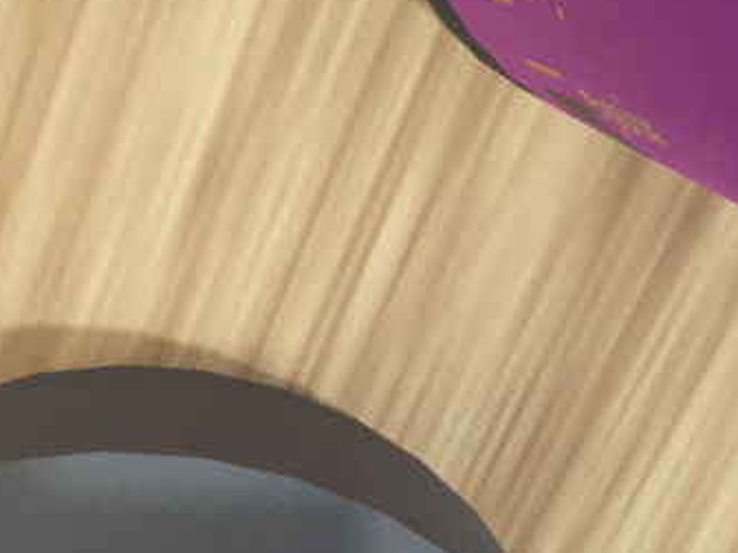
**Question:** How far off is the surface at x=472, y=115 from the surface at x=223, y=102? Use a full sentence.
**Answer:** From the surface at x=223, y=102 to the surface at x=472, y=115 it is 2.6 centimetres.

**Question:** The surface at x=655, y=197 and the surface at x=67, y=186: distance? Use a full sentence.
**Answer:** The 3D distance between the surface at x=655, y=197 and the surface at x=67, y=186 comes to 6.3 centimetres.

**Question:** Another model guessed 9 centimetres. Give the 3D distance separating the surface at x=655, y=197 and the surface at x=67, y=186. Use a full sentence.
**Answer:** The 3D distance between the surface at x=655, y=197 and the surface at x=67, y=186 comes to 6.3 centimetres.

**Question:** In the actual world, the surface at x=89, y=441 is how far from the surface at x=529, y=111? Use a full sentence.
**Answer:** Between the surface at x=89, y=441 and the surface at x=529, y=111, the distance is 5.8 centimetres.

